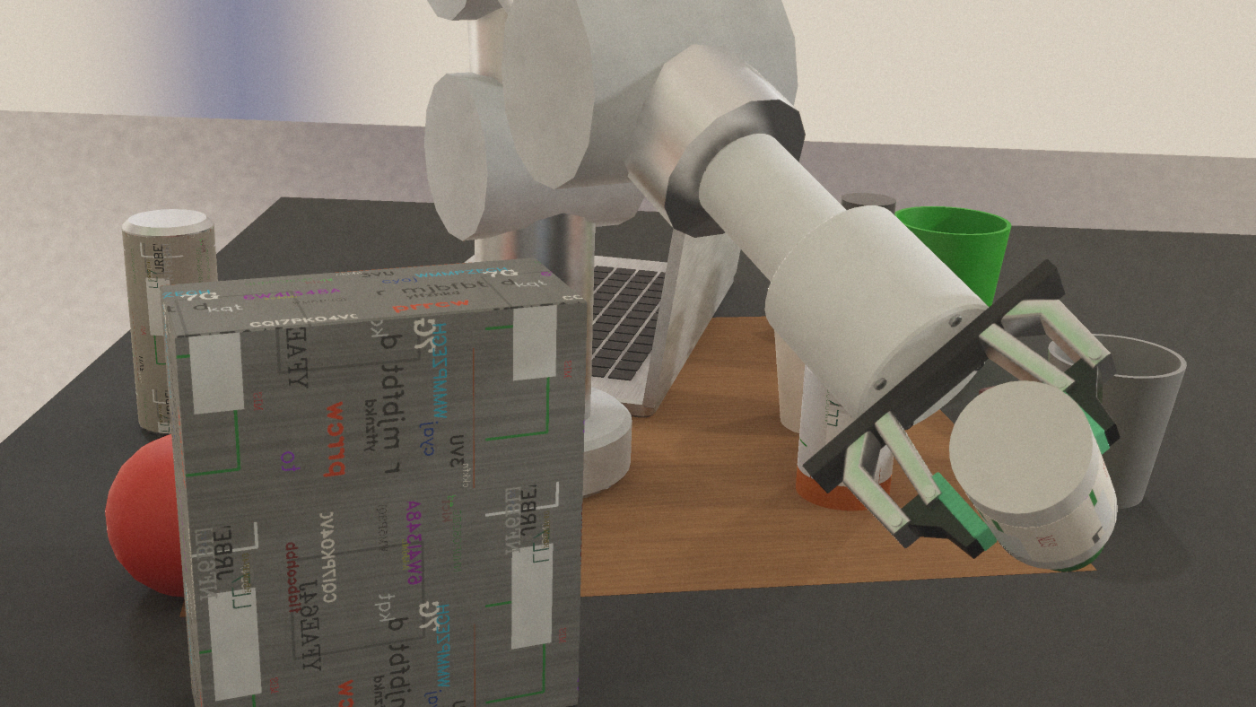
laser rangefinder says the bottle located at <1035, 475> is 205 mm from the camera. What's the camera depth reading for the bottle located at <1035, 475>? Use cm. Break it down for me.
Depth = 20.5 cm (as stated)
Answer: 20.5 cm
